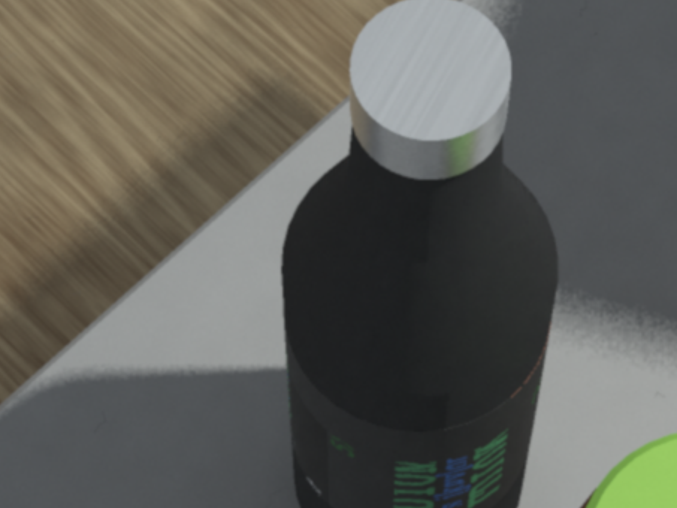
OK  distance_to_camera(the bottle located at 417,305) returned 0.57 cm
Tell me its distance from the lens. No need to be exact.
I think there's been a mix-up: it looks like 0.57 m, not 0.57 cm.
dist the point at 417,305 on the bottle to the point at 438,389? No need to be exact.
About 0.03 m
